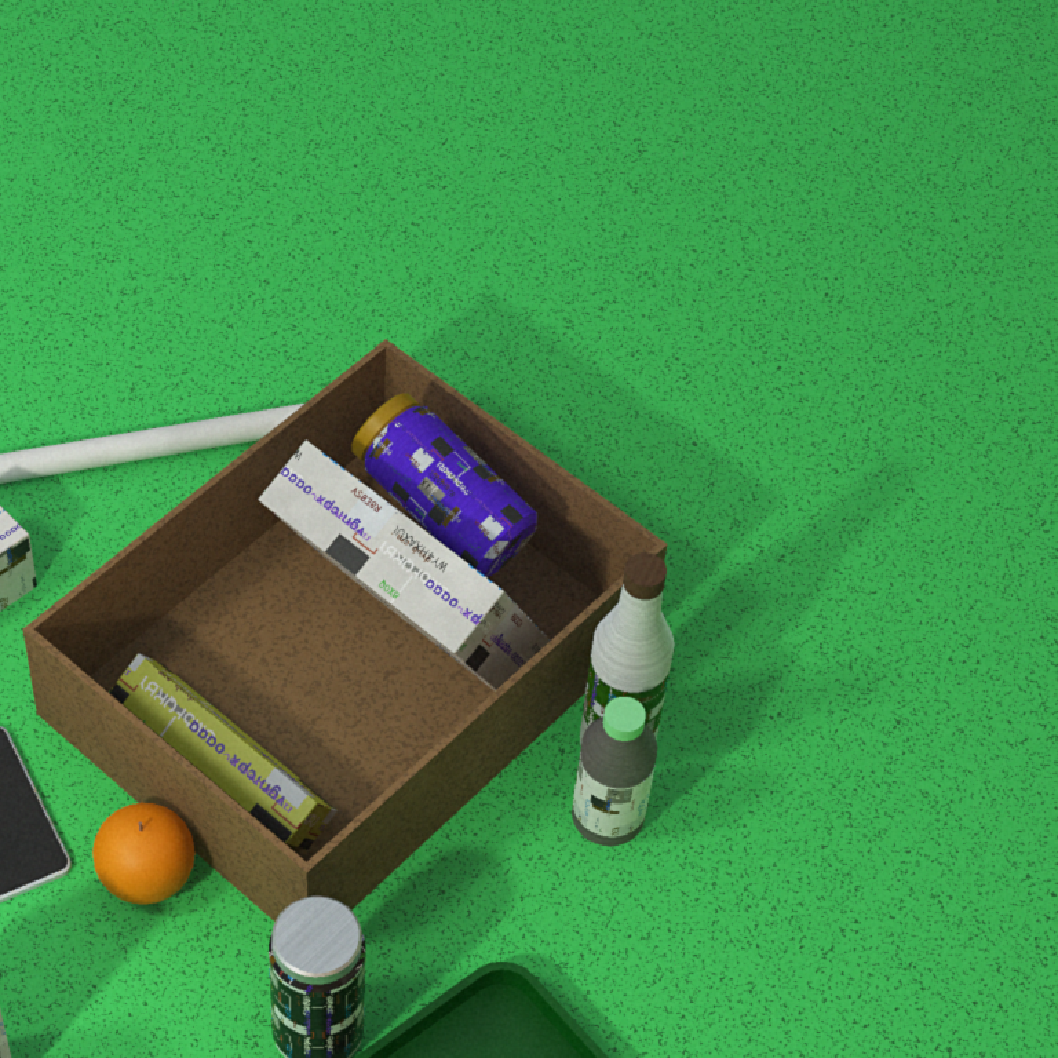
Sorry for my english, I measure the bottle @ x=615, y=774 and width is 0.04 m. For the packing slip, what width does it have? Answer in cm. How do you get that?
Real size = 4.0 cm (given)
So the width is 4.0 cm.
